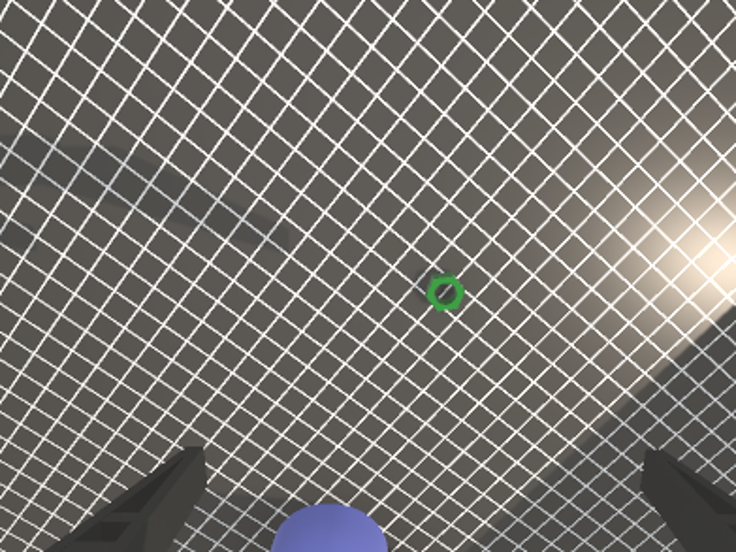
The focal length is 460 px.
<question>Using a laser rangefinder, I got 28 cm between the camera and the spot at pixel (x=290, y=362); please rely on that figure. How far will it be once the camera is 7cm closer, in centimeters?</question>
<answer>21cm.</answer>
